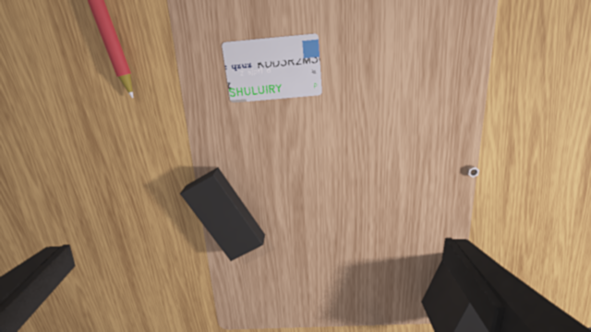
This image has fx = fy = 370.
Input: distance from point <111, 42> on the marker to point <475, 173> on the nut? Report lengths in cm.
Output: 35.9
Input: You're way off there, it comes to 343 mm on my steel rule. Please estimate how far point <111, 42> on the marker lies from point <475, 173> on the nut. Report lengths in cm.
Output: 34.3
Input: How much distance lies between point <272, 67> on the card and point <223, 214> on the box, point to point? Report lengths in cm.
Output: 14.2
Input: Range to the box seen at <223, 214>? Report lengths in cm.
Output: 34.9
